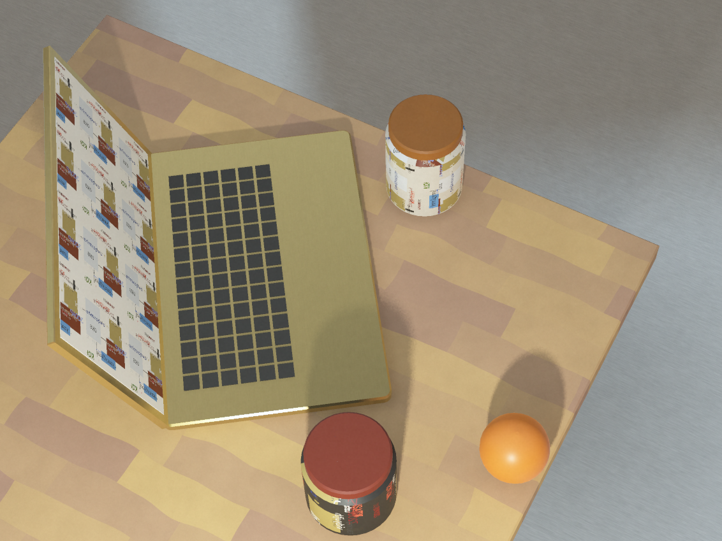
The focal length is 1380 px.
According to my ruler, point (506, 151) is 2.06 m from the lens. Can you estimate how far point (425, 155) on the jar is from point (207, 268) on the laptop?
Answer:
approx. 0.22 m
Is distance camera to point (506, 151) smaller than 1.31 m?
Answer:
no
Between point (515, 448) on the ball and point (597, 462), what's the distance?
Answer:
approx. 0.73 m
